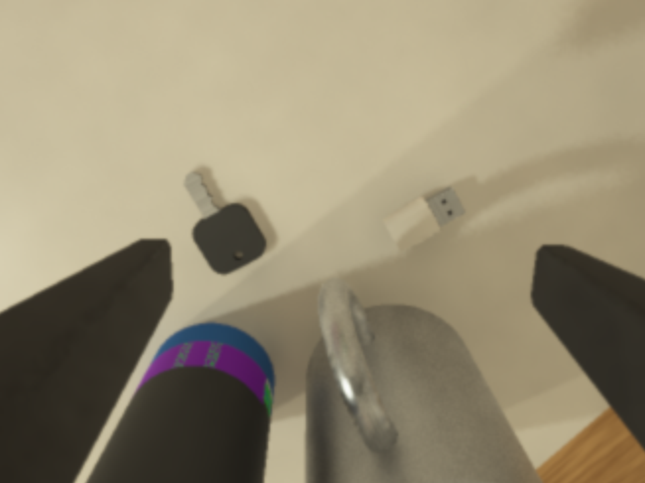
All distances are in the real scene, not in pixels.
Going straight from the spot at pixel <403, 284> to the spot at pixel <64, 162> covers 15 centimetres.
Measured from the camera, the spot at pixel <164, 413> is 17 centimetres away.
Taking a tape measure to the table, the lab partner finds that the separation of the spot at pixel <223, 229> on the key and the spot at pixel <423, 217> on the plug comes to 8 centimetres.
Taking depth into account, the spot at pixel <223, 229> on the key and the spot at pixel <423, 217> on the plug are 8 centimetres apart.
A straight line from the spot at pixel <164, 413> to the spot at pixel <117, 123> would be 11 centimetres long.
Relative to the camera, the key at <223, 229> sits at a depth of 20 centimetres.
